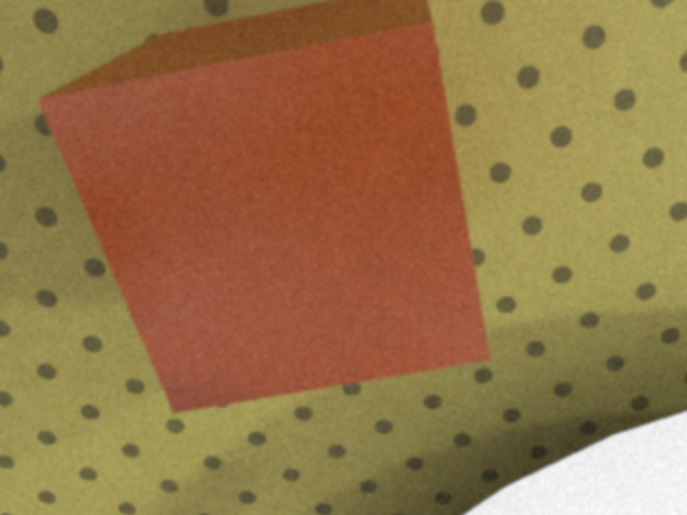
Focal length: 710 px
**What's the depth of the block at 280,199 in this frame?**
85 mm

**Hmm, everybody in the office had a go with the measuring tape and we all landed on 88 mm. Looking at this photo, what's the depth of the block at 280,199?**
88 mm

